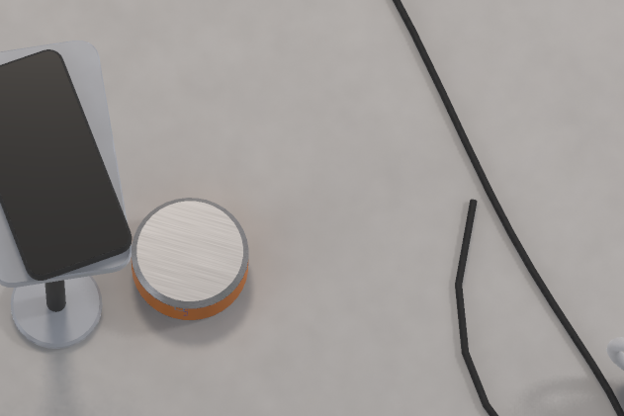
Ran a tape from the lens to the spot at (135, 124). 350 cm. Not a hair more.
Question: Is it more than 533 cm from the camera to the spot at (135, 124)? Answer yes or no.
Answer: no

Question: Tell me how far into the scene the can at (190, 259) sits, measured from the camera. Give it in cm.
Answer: 343 cm

